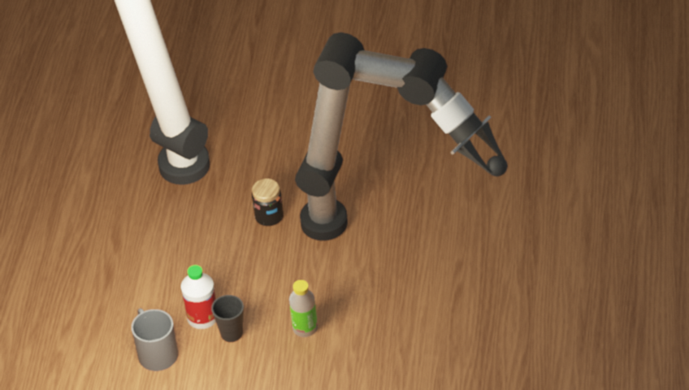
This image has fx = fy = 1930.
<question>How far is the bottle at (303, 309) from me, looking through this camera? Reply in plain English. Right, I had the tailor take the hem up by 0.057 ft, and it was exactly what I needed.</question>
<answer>Measured from the camera, the bottle at (303, 309) is 13 ft away.</answer>
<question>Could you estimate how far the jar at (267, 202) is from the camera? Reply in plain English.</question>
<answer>Relative to the camera, the jar at (267, 202) sits at a depth of 13.7 ft.</answer>
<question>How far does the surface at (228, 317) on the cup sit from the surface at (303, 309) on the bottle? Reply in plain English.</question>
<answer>As the crow flies, the surface at (303, 309) on the bottle to the surface at (228, 317) on the cup is 0.6 ft.</answer>
